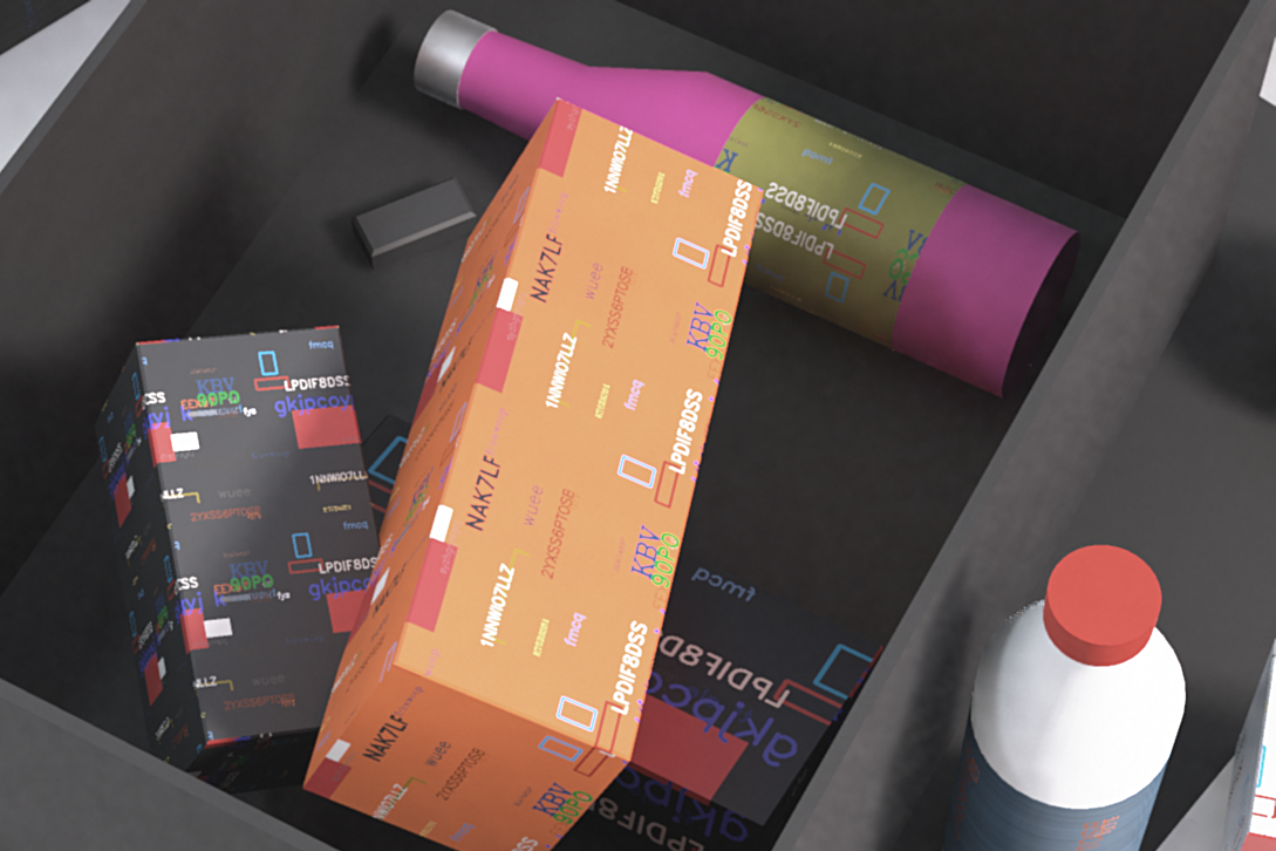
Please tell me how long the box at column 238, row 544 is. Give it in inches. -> 5.3 inches
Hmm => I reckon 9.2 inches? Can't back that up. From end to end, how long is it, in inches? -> 5.3 inches
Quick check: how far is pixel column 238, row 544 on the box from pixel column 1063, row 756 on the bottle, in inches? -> 9.4 inches
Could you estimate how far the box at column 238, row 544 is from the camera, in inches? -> 37.7 inches
